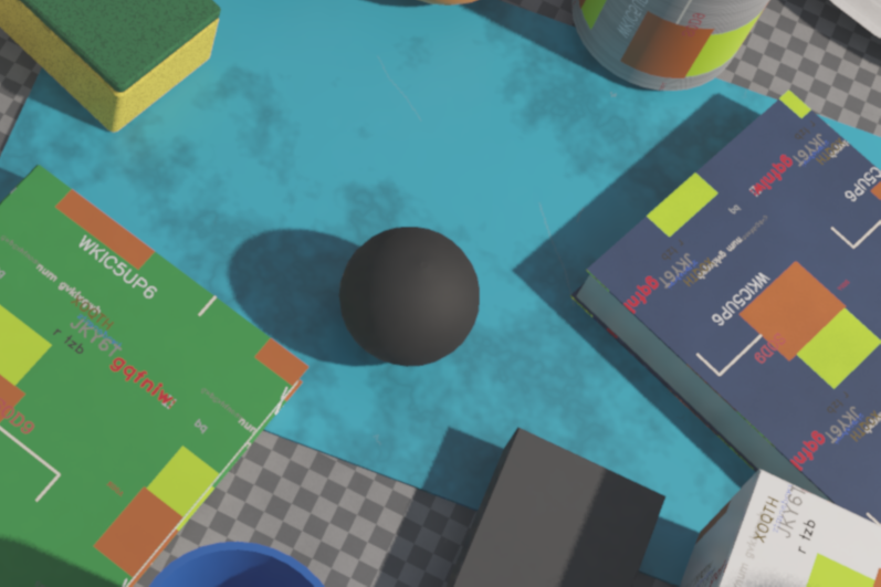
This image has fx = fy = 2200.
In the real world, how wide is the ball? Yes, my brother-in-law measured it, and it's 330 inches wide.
330 inches can't be right. It looks like about 2.2 inches.
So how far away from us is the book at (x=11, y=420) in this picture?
33.7 inches
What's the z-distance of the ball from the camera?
33.9 inches
